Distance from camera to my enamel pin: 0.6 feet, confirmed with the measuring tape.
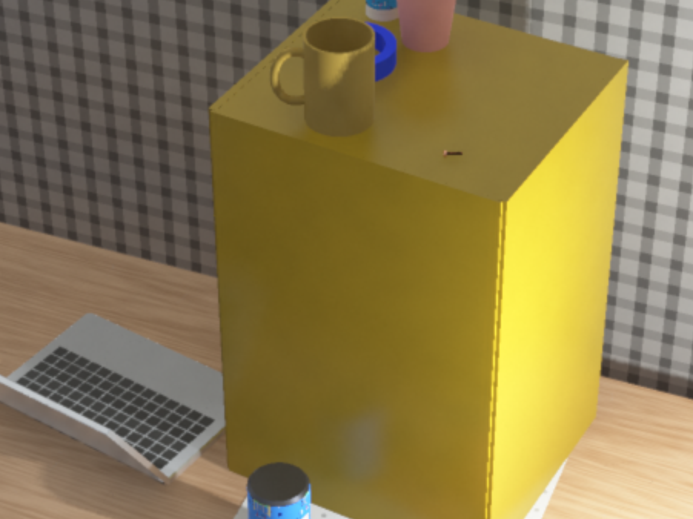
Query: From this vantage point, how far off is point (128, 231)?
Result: 10.4 feet
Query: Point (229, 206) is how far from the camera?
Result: 7.5 feet
